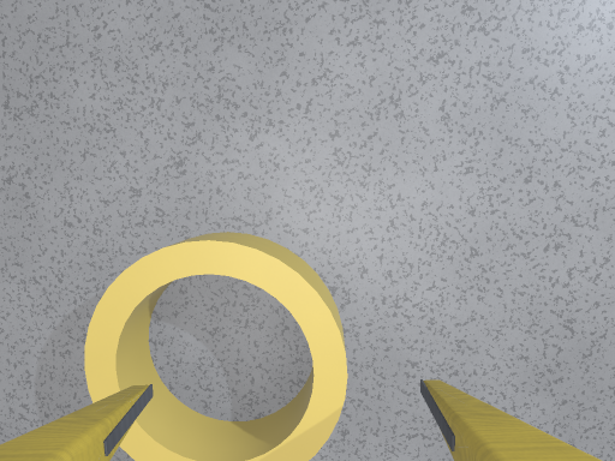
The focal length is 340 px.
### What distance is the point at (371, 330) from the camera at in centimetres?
14.6

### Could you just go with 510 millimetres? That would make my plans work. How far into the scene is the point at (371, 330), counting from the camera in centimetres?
14.6

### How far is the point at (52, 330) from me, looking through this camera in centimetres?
15.4

